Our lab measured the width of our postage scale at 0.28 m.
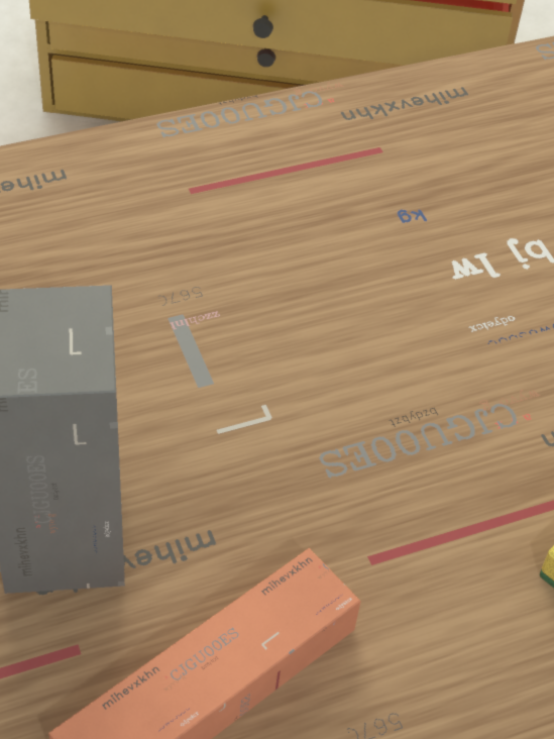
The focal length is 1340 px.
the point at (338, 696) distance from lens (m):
0.78
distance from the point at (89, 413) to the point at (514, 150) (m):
0.542
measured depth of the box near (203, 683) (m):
0.741
